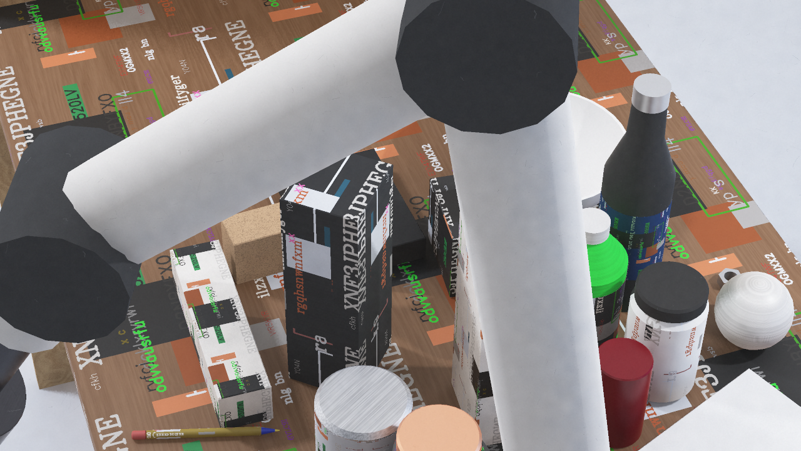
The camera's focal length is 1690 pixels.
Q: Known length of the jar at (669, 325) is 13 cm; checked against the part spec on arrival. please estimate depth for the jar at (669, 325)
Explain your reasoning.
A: True size = 13.0 cm (as stated)
Edge pixels: (650, 400), (677, 263)
Size in the image = √((677 − 650)² + (400 − 263)²) = 140 px
Distance from the camera = focal length × true size ÷ size in the image = 1690 × 13.0 ÷ 140 = 156.9 cm
